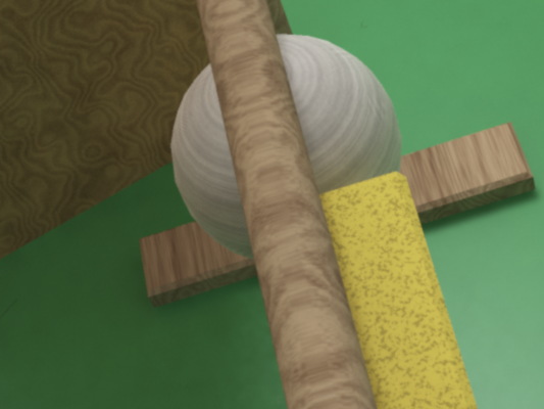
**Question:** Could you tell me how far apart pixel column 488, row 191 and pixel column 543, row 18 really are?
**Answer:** approx. 10.1 centimetres

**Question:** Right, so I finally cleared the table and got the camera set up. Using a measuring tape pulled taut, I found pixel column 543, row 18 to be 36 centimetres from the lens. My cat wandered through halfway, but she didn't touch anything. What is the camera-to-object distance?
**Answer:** 36 centimetres

